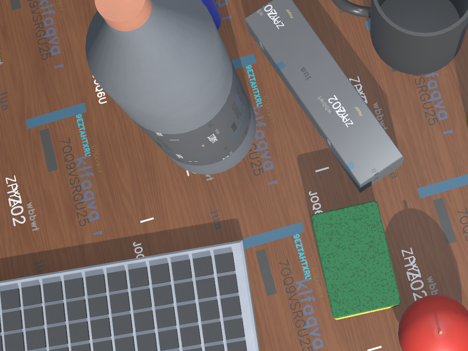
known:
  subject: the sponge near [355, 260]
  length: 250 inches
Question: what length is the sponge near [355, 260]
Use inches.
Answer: 250 inches can't be right. It looks like about 4 inches.

